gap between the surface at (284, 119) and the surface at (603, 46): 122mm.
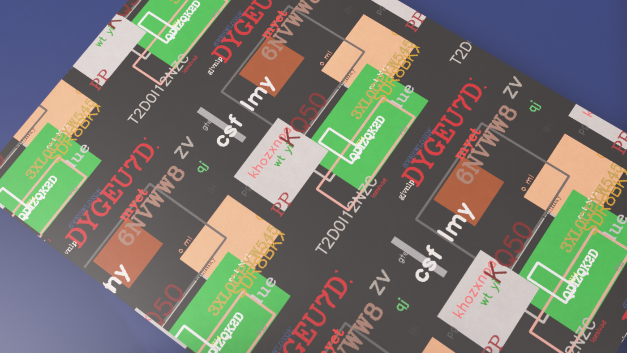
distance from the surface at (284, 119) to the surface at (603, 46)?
122mm.
